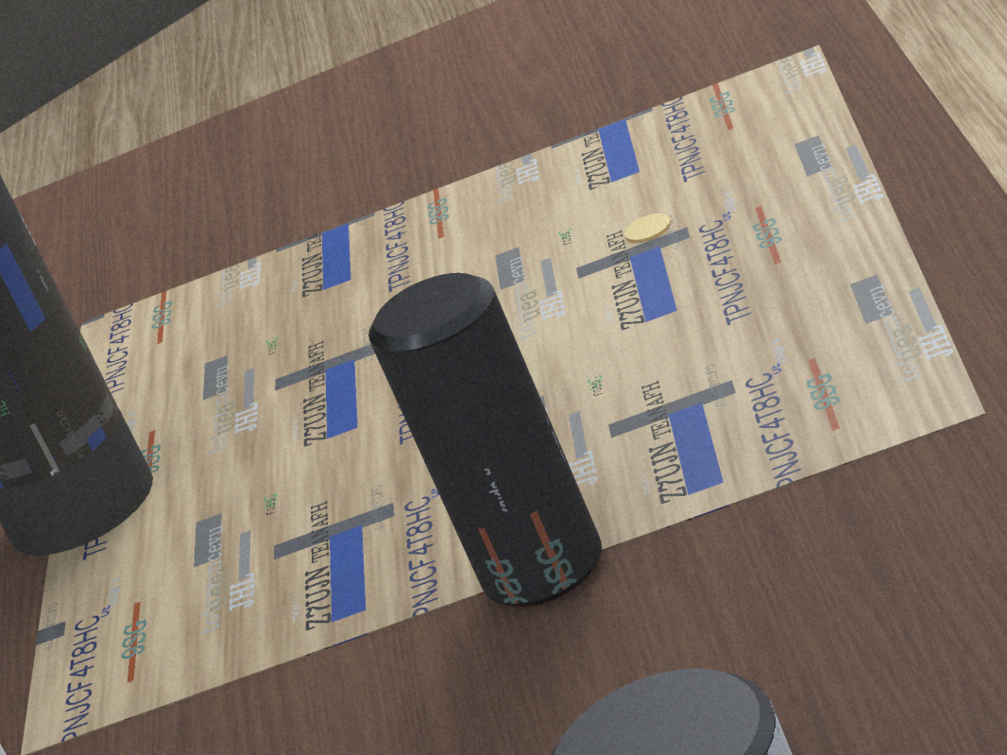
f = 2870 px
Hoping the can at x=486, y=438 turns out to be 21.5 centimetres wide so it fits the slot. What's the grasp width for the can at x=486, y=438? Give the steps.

Depth ≈ 114.3 cm
Opposite edges: (426, 466), (547, 414)
Span in pixels = √((547 − 426)² + (466 − 414)²) = 132 px
Physical span = depth × span in pixels / focal length = 114.3 × 132 / 2870 = 5.3 cm
